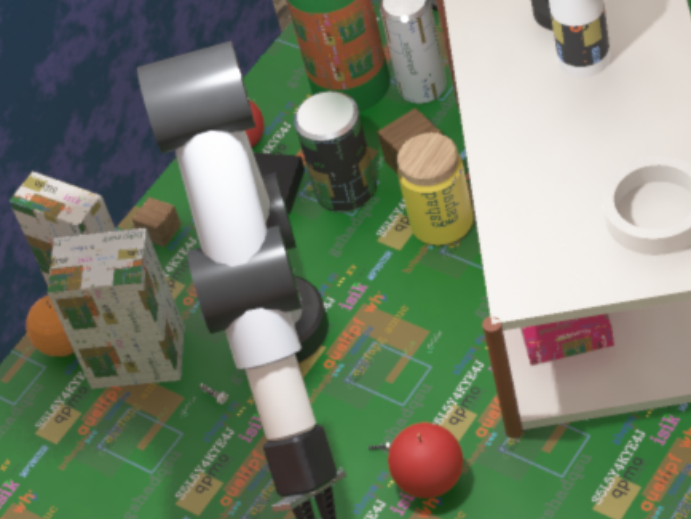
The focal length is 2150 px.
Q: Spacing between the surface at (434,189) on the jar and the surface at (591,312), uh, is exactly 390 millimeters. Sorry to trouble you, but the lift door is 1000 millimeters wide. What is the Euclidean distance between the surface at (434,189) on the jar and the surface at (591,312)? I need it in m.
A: 0.39
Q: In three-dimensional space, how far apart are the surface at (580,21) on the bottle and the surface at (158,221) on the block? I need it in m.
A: 0.71
